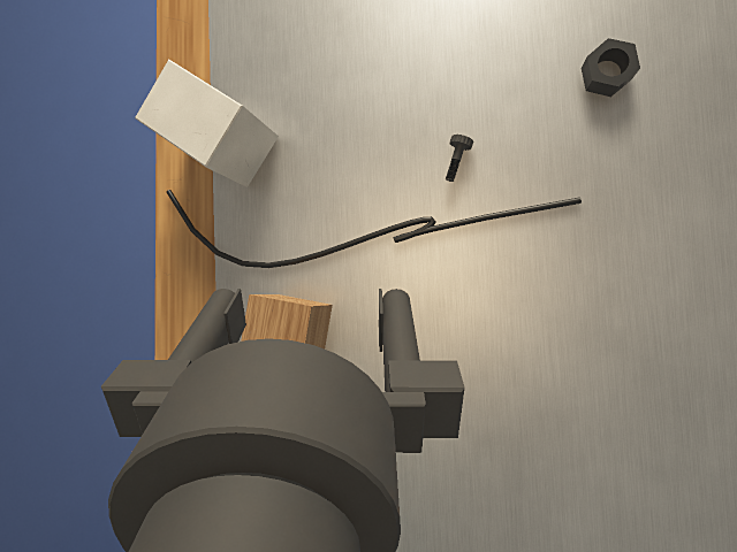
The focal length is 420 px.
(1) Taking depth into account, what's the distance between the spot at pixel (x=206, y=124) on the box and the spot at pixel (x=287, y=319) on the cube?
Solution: 5.1 inches
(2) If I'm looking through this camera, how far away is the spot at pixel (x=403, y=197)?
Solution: 11.1 inches
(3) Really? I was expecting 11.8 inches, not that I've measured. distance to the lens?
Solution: 11.1 inches
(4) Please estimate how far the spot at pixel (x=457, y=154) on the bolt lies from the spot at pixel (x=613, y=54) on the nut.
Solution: 4.1 inches
